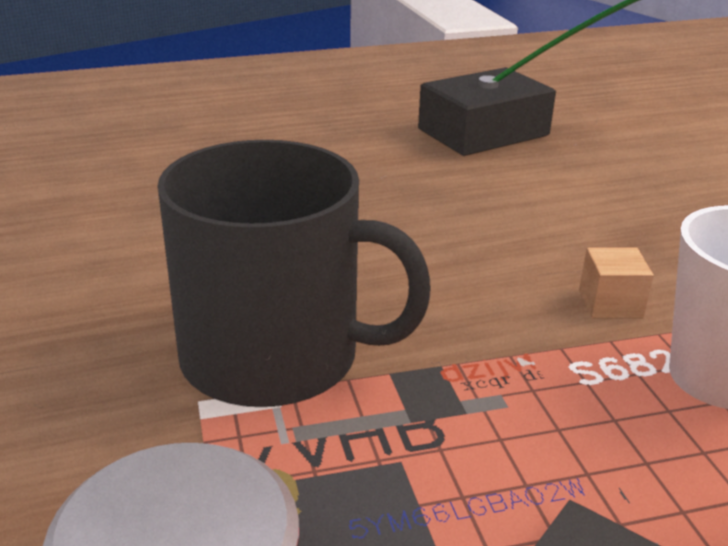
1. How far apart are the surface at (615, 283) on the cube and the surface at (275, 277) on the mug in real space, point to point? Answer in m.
Straight-line distance, the surface at (615, 283) on the cube to the surface at (275, 277) on the mug: 0.19 m.
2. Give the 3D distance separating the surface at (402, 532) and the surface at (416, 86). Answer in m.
In the real scene, the surface at (402, 532) and the surface at (416, 86) are separated by 0.52 m, point to point.
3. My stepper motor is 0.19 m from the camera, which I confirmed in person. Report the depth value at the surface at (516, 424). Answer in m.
In camera coordinates, the surface at (516, 424) has a depth of 0.38 m.
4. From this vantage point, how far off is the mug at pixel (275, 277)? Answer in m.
The range from the camera to the mug at pixel (275, 277) is 0.35 m.
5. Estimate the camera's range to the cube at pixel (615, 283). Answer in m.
The cube at pixel (615, 283) is at a depth of 0.44 m.
